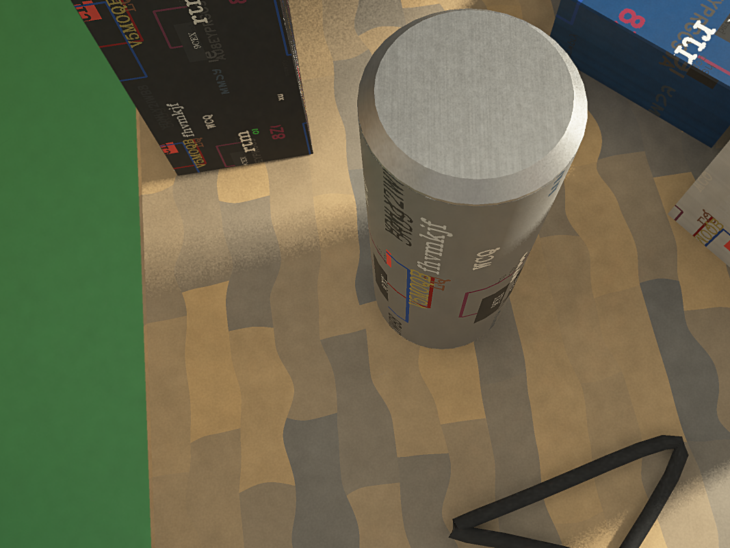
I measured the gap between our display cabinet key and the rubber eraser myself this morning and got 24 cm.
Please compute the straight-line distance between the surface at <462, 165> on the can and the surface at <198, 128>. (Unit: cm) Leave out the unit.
15.5
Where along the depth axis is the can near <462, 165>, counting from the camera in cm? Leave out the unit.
14.9
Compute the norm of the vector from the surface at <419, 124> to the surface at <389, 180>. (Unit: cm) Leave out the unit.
1.4
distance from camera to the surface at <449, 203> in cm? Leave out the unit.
15.2
